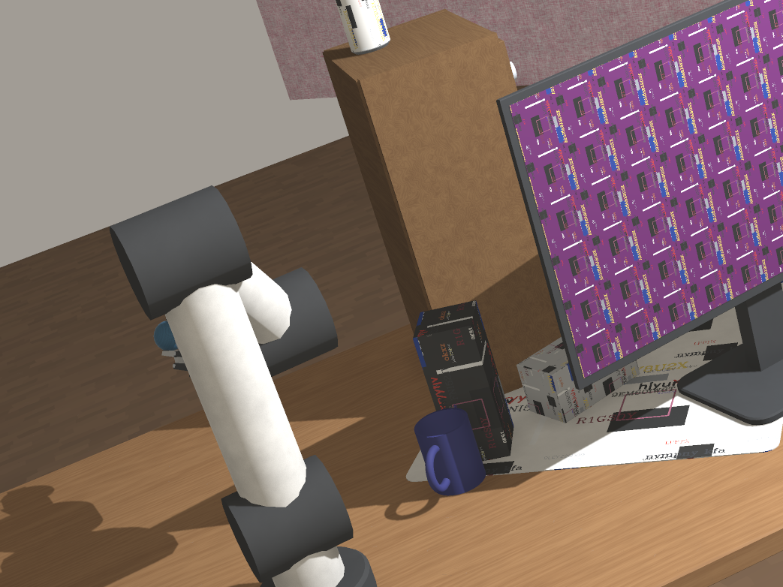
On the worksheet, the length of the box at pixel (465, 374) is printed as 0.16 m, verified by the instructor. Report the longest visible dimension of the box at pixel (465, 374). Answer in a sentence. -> Along its longest axis, the box at pixel (465, 374) measures 0.16 m.
